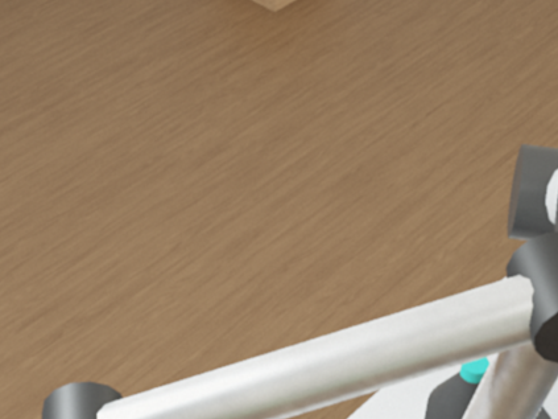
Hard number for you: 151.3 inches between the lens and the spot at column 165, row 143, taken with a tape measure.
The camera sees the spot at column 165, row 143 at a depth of 151.3 inches.
